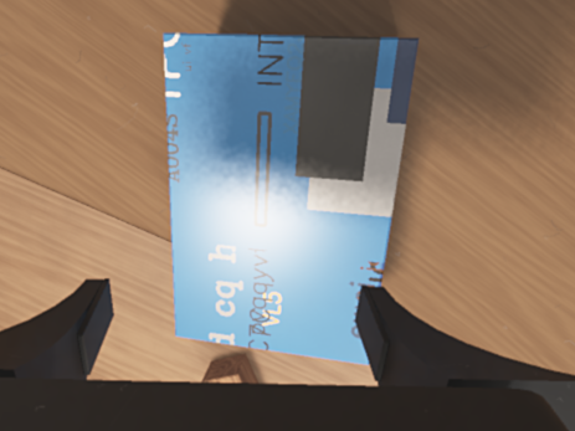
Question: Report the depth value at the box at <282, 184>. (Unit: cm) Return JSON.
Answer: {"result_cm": 20.6}

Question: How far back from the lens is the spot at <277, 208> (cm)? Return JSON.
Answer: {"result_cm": 21}

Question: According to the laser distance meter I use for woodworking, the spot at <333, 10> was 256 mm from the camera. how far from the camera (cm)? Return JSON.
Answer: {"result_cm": 25.6}

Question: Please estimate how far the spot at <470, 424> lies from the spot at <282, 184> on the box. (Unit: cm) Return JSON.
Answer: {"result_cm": 14.5}

